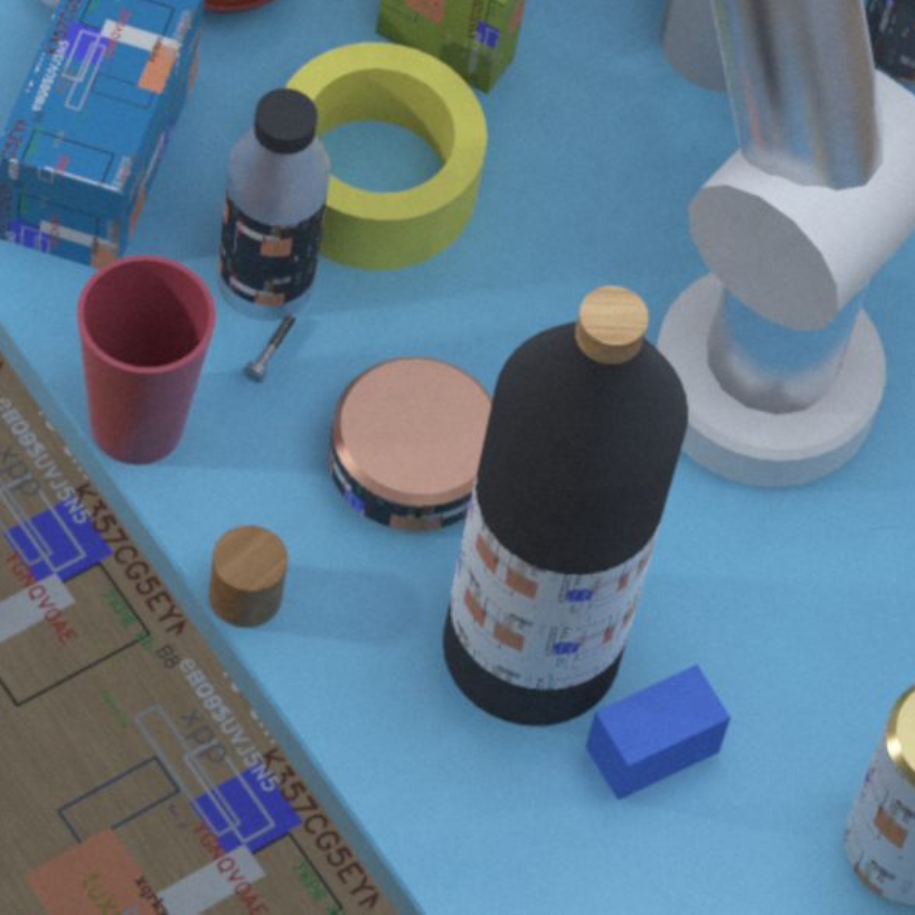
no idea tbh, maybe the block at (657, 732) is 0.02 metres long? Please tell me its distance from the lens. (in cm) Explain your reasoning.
Real size ≈ 6.5 cm
Opposite edges: (596, 761), (719, 702)
Size in the image = √((719 − 596)² + (761 − 702)²) = 136 px
Focal length ≈ 4690 px
Distance from the camera = focal length × real size / size in the image = 4690 × 6.5 / 136 = 224.2 cm
